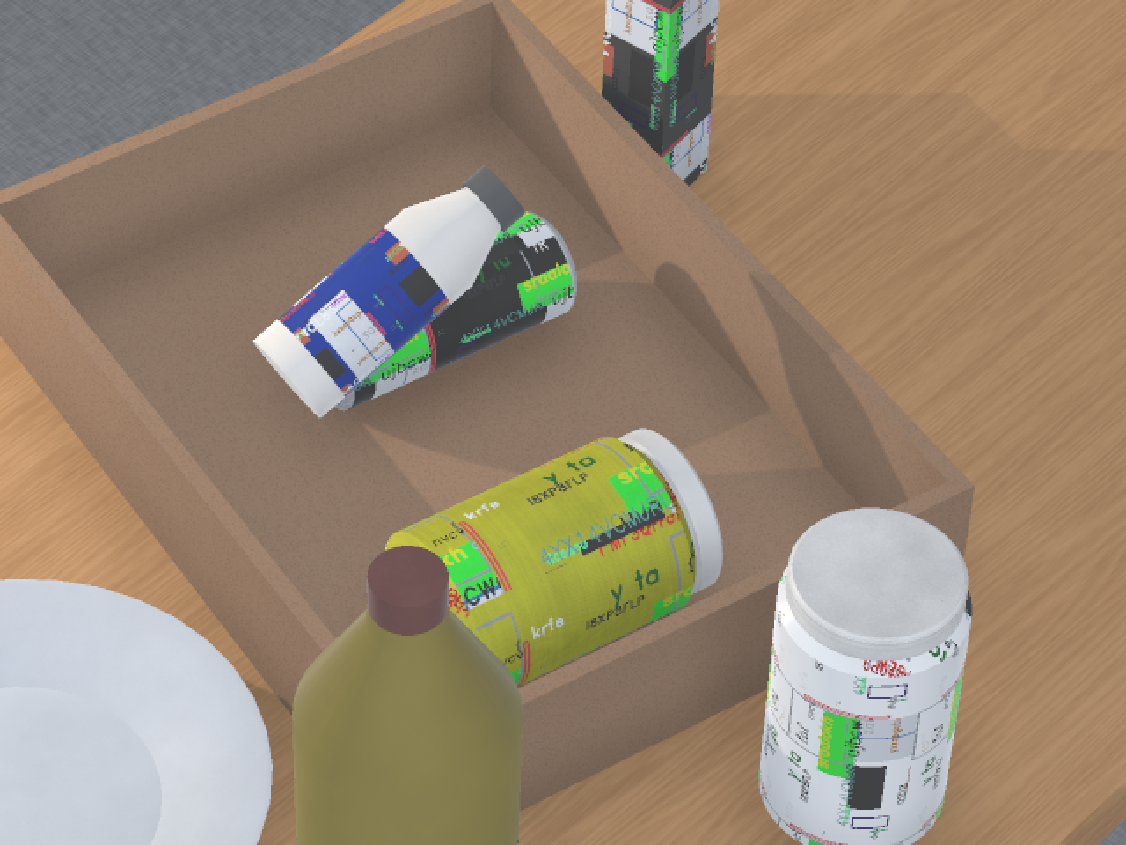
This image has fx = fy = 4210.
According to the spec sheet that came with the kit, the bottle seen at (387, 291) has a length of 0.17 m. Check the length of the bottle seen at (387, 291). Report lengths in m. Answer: 0.17 m
